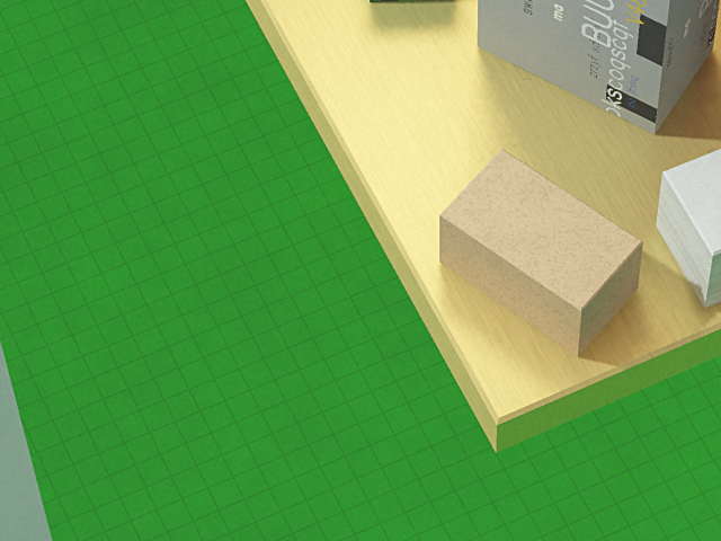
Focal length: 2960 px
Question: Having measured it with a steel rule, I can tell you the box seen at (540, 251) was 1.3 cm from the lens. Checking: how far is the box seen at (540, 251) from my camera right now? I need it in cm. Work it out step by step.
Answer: 1.3 cm can't be right, so I'll go by the picture.
Real size: about 8.7 cm
Edges: (458, 195), (621, 306)
Size in pixels = sqrt((621 - 458)^2 + (306 - 195)^2) = 197 px
Distance from the camera = focal length * real size / size in pixels = 2960 * 8.7 / 197 = 130.7 cm
